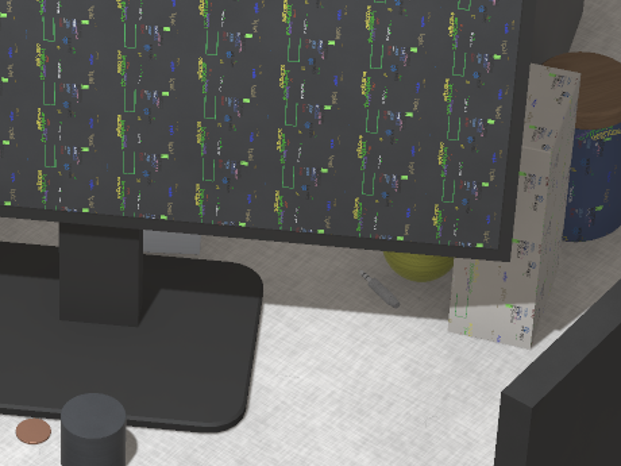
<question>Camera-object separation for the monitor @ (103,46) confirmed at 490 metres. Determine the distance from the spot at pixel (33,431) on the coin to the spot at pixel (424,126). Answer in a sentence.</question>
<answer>That's roughly 0.34 metres.</answer>
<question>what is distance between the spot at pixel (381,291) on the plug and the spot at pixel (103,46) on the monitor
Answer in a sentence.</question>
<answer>It's about 0.33 metres.</answer>
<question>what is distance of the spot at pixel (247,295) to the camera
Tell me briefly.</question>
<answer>Depth: 2.47 metres.</answer>
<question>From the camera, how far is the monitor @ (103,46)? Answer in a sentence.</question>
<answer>About 2.27 metres, going by the photo. Is 490 metres a typo?</answer>
